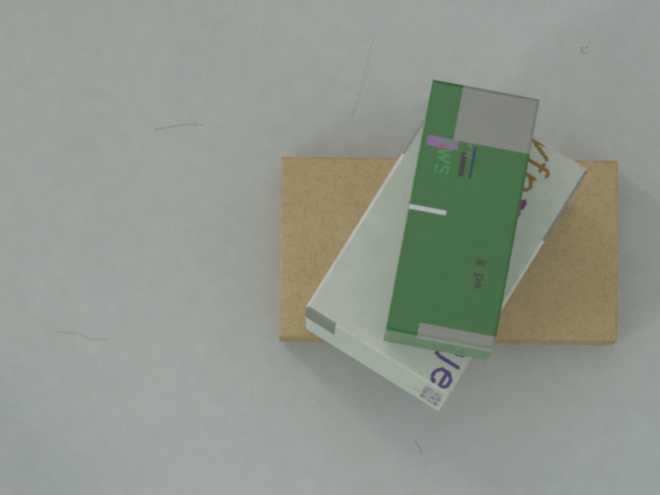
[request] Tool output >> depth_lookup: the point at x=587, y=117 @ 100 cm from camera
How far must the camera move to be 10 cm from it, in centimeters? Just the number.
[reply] 90
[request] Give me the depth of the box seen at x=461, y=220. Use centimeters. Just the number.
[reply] 87
